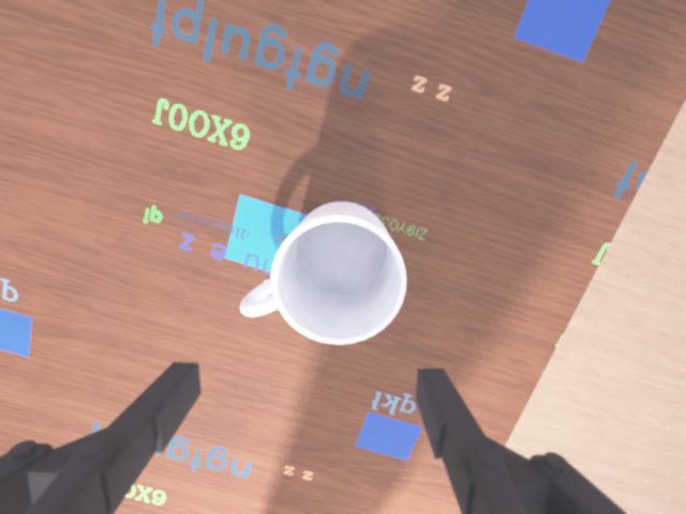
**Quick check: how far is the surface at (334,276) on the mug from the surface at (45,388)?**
29.7 cm

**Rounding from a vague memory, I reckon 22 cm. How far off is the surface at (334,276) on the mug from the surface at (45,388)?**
29.7 cm

